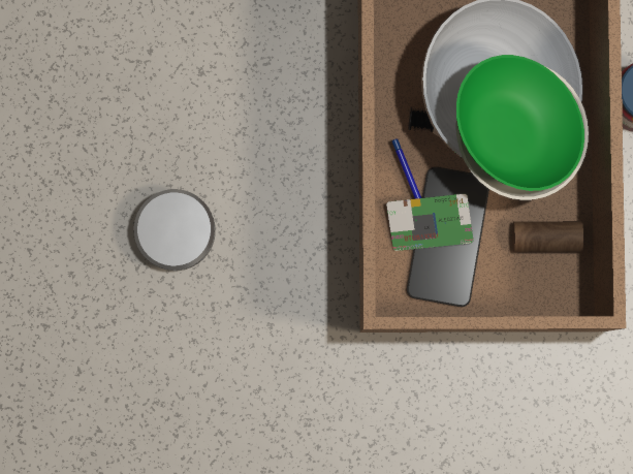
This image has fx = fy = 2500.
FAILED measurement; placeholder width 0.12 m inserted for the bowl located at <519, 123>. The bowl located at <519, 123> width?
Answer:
Roughly 0.15 m
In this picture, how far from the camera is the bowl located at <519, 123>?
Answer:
Roughly 2.55 m
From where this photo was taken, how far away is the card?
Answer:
Roughly 2.64 m
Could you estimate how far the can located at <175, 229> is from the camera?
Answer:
Roughly 2.62 m
